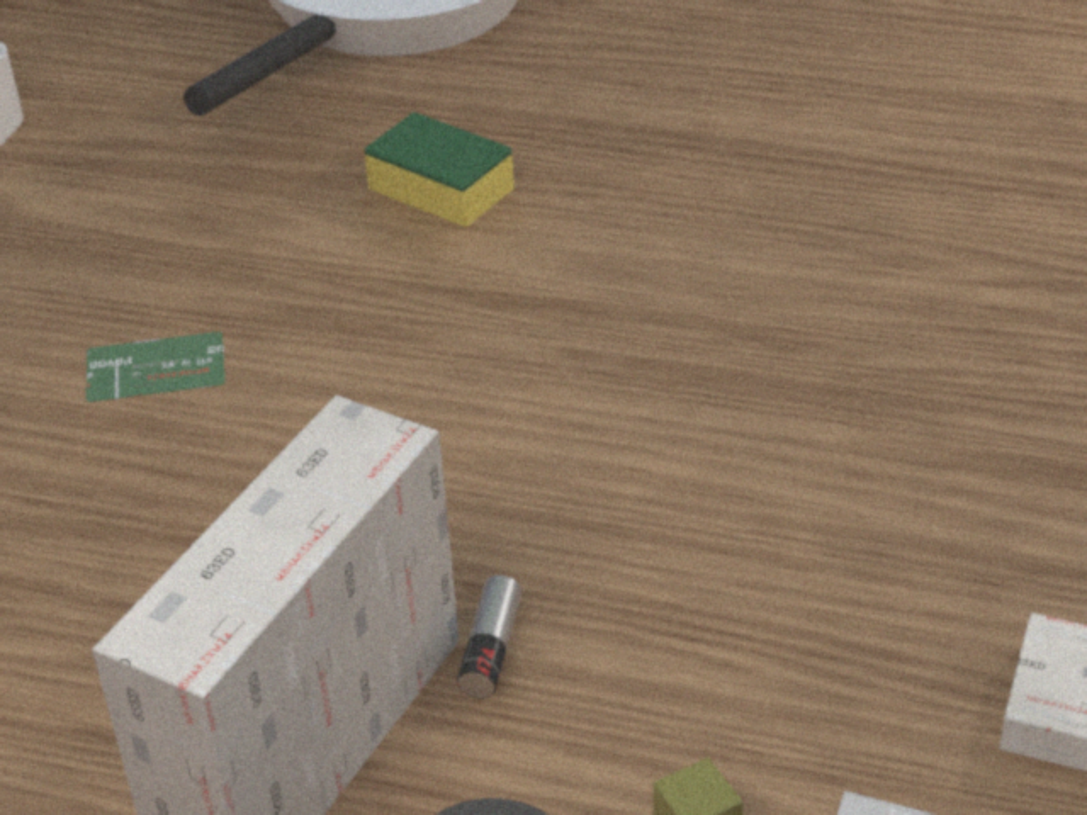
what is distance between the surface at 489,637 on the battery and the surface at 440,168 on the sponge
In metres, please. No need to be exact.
Around 0.42 metres.
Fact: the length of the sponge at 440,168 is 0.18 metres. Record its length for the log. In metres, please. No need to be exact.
0.18 metres.
